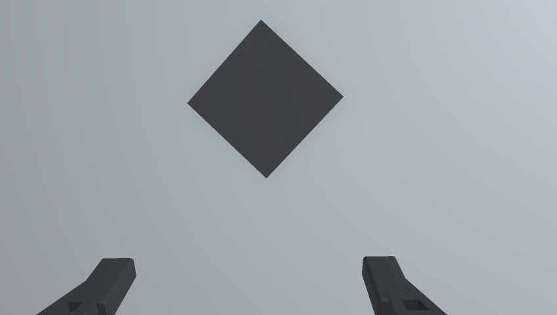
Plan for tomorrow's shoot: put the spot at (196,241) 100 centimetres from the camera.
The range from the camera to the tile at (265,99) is 26 centimetres.
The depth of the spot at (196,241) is 28 centimetres.
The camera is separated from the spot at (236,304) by 27 centimetres.
